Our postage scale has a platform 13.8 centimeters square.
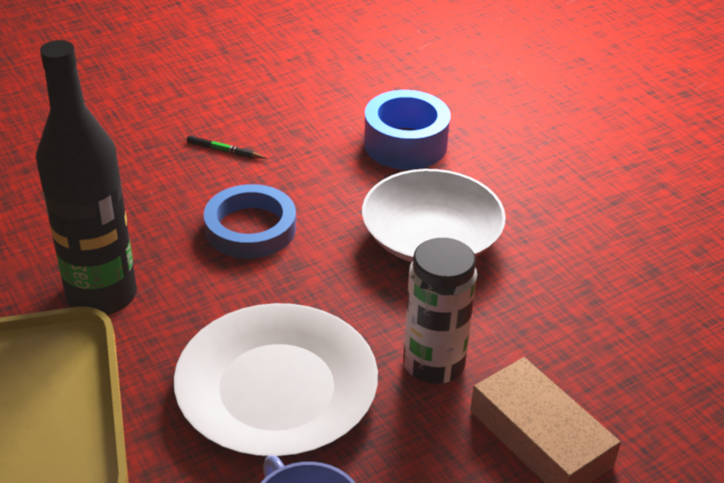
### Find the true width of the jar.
6.1 centimeters

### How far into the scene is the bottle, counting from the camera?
103.3 centimeters

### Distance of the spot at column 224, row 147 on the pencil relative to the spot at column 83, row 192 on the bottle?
34.8 centimeters

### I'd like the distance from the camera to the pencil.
136 centimeters

